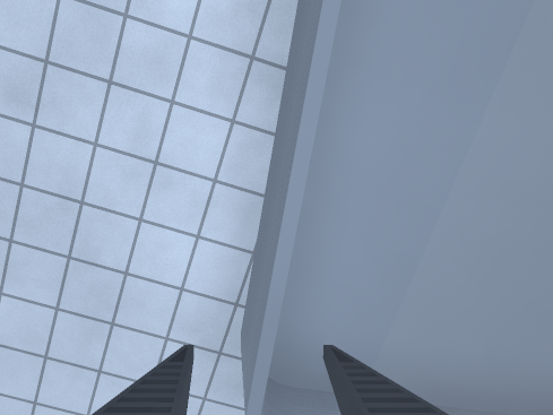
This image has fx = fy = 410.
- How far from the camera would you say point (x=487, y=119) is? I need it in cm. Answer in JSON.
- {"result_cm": 20.8}
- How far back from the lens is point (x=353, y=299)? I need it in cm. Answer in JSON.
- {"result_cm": 22}
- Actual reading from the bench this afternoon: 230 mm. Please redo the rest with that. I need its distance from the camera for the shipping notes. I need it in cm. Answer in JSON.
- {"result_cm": 23}
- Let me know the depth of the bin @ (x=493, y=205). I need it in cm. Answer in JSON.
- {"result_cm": 22.8}
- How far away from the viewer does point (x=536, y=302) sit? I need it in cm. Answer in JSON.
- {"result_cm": 24.3}
